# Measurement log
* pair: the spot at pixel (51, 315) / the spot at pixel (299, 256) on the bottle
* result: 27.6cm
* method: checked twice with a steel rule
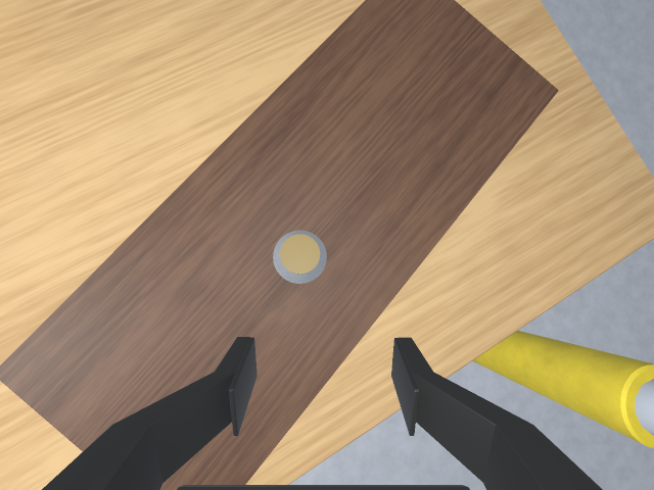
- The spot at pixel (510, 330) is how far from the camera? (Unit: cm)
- about 33.9cm
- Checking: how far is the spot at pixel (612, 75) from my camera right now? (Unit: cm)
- about 149.7cm
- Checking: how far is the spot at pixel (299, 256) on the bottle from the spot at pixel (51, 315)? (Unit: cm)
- 27.6cm
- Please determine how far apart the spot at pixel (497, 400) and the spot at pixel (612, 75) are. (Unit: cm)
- about 172.3cm
